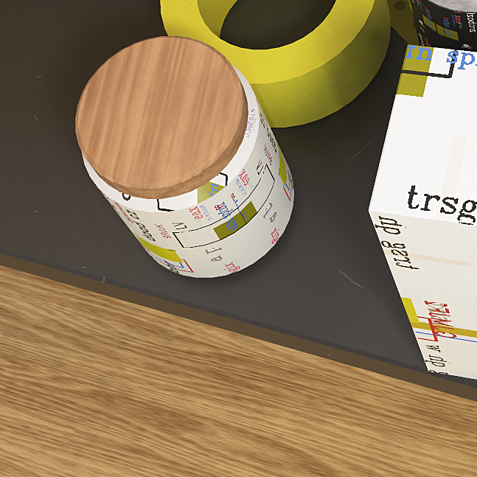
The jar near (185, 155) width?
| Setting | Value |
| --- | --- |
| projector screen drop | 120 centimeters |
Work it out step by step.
Distance: about 65.4 cm
Endpoints: (115, 209), (258, 102)
Apparent size = sqrt((258 - 115)^2 + (209 - 102)^2) = 179 px
Focal length: about 1410 px
True size = distance * apparent size / focal length = 65.4 * 179 / 1410 = 8.3 cm
